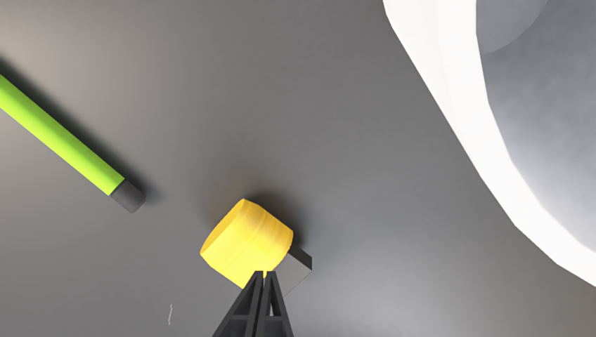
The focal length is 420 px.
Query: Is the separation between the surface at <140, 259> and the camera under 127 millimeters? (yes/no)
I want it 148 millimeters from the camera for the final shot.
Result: No.
